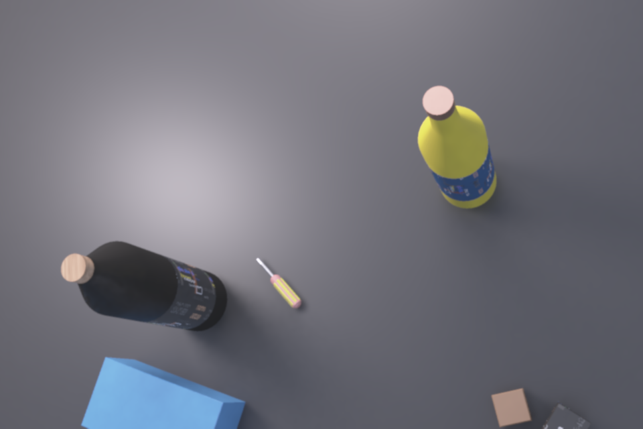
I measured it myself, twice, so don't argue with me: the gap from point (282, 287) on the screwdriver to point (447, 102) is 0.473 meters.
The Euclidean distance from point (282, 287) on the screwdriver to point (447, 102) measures 0.473 meters.
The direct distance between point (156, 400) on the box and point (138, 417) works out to 0.037 meters.
